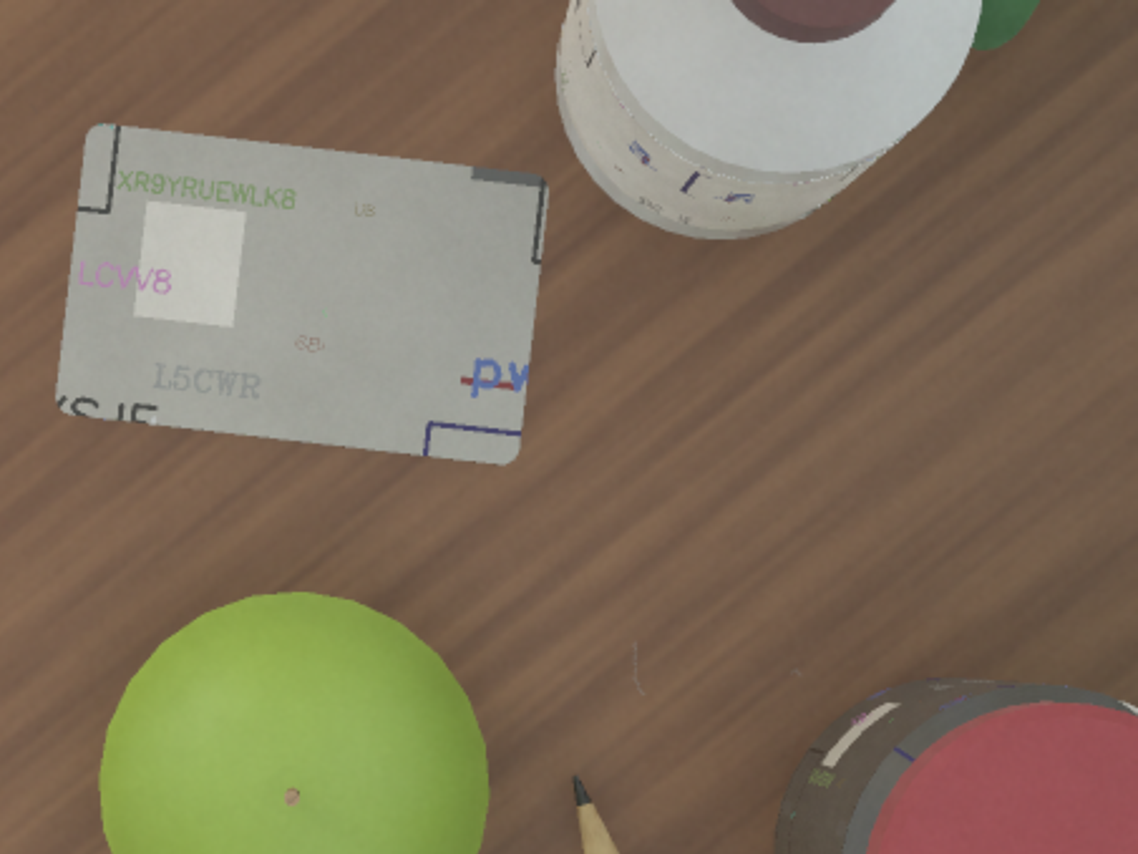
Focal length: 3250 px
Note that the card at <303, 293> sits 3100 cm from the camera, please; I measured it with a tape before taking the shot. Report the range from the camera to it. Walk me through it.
3100 cm can't be right, so I'll go by the picture.
True size ≈ 8.6 cm
Edges: (70, 267), (533, 321)
Size in the image = √((533 − 70)² + (321 − 267)²) = 466 px
Depth = focal length × true size / size in the image = 3250 × 8.6 / 466 = 60.0 cm
